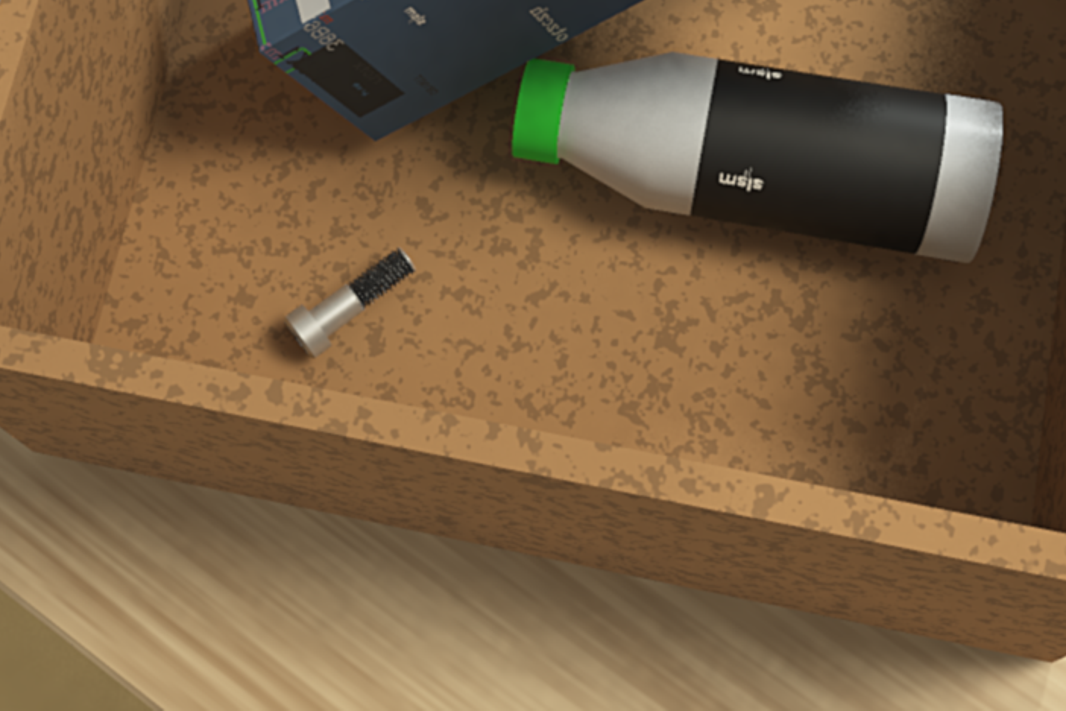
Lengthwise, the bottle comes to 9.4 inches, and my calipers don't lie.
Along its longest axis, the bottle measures 9.4 inches.
